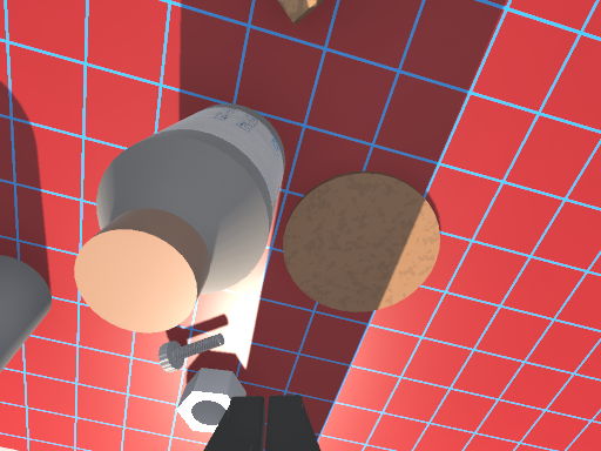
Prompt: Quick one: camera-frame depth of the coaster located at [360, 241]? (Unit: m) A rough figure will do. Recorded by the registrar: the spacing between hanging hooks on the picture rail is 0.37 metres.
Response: 0.22

